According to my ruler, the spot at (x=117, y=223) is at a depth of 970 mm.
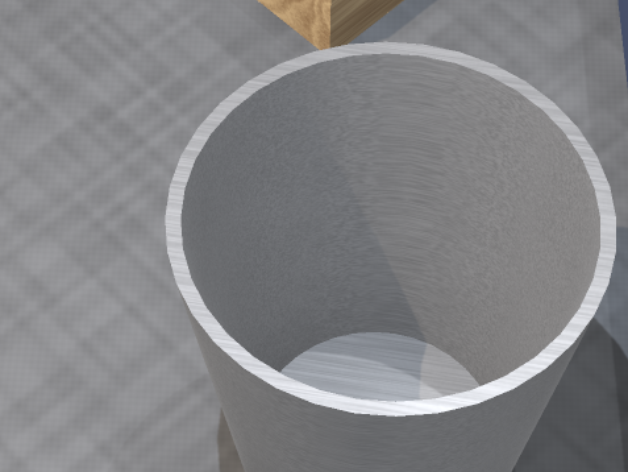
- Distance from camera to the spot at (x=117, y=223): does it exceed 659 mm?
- yes
